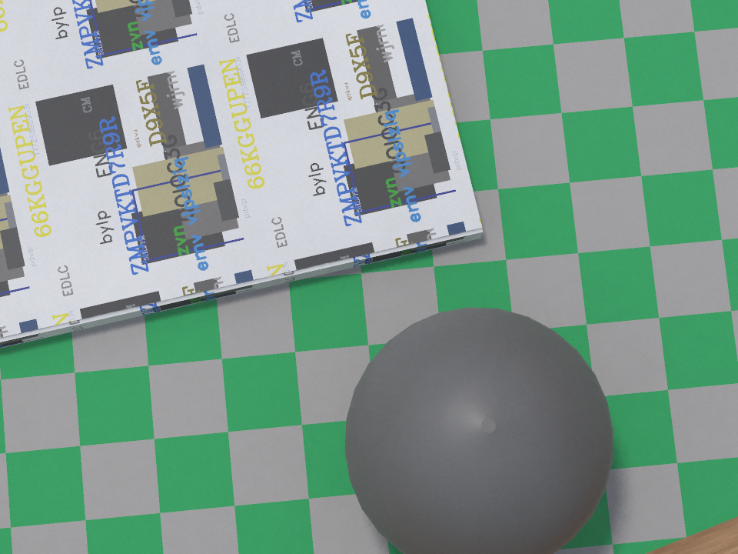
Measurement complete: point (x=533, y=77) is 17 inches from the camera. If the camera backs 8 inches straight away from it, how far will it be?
25 inches
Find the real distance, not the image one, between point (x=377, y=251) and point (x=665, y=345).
2.4 inches
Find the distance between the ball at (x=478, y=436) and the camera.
14.5 inches
